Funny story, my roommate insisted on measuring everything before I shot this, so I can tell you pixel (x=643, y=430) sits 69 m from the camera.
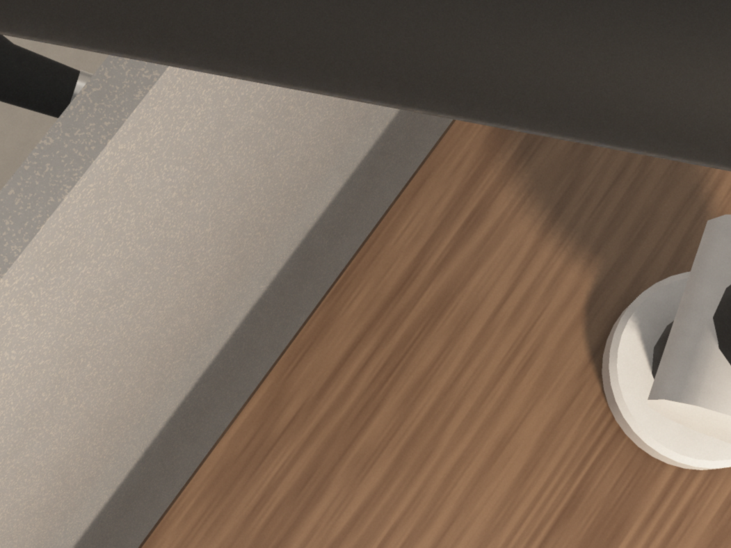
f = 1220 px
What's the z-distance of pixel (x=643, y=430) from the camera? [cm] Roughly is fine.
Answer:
It looks closer to 69 cm, so I'd double-check that 69 m.
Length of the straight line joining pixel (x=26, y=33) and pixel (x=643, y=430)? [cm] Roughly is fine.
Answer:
47 cm.
